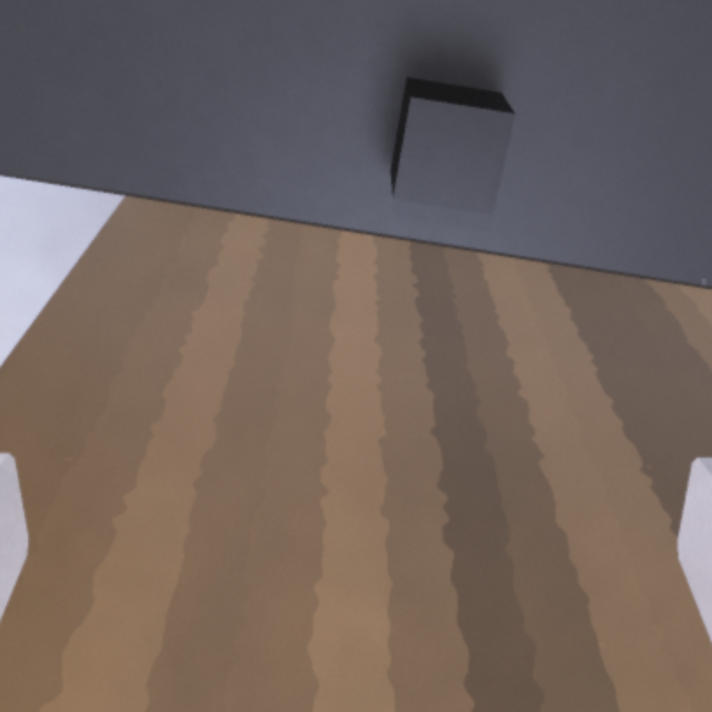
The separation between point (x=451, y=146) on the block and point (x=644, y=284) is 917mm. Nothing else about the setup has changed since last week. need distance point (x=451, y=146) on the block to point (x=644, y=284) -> 917mm
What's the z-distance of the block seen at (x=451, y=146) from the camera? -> 257mm
